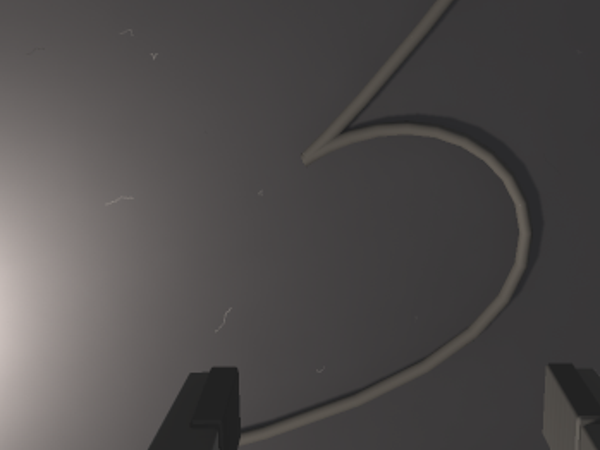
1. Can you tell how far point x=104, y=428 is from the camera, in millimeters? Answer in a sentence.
It's about 334 mm away.
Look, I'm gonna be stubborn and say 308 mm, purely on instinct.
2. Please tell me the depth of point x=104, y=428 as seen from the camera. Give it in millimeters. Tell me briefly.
Roughly 334 mm.
